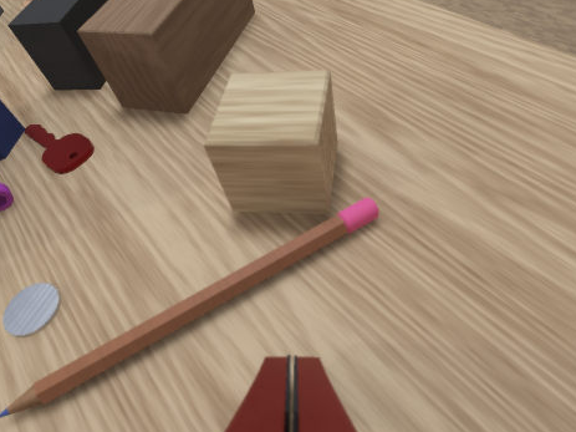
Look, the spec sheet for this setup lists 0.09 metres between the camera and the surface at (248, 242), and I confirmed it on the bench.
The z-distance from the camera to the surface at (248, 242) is 0.09 metres.
